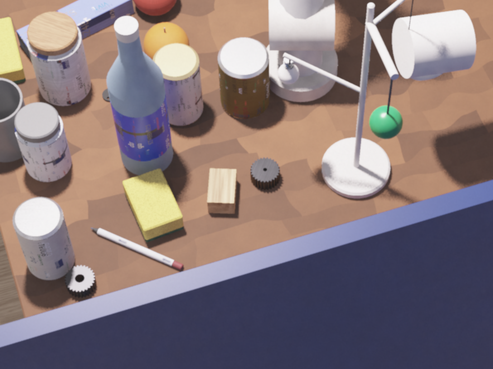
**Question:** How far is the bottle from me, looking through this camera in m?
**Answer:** 1.75

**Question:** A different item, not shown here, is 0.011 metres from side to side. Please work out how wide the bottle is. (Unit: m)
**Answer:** 0.07

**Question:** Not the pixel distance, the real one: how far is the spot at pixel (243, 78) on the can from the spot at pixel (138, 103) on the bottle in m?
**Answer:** 0.18

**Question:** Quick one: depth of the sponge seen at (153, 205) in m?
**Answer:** 1.84

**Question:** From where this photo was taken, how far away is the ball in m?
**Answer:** 1.64

